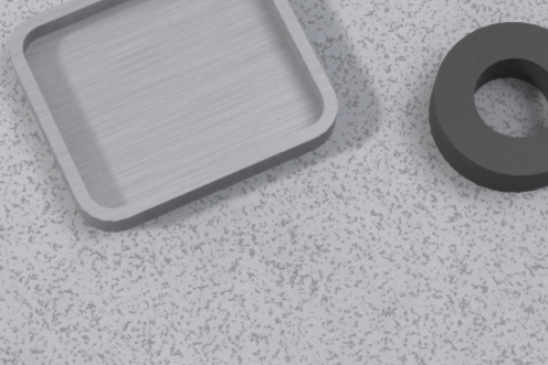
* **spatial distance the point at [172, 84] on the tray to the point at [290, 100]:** 4.5 cm
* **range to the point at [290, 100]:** 83 cm
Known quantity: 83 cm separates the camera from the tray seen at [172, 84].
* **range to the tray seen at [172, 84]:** 83 cm
